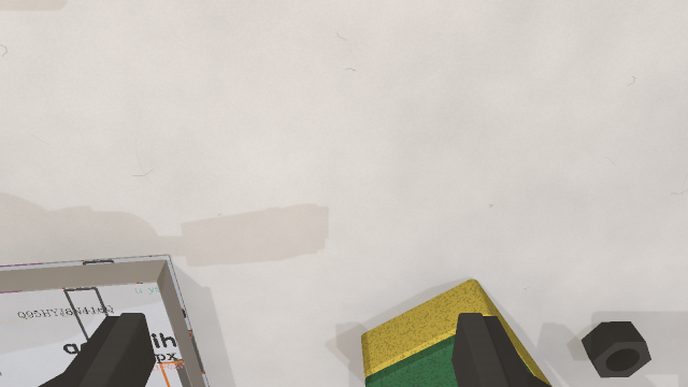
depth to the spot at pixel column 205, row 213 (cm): 20
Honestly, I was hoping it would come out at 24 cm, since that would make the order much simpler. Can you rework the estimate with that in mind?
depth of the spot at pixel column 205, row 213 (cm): 20
